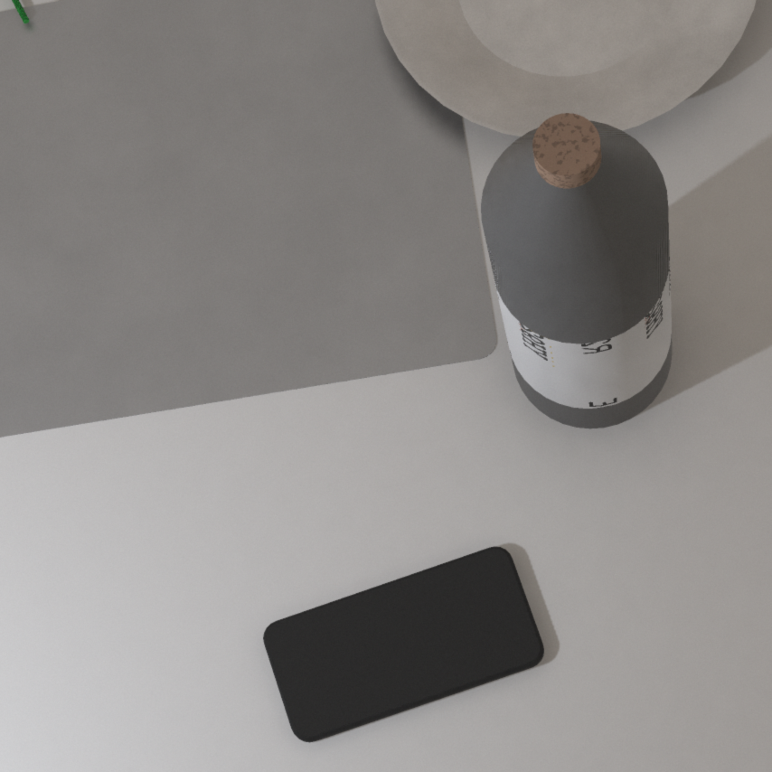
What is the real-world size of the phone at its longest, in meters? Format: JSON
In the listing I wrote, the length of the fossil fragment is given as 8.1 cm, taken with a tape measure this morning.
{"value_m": 0.14}
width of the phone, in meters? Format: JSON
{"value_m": 0.07}
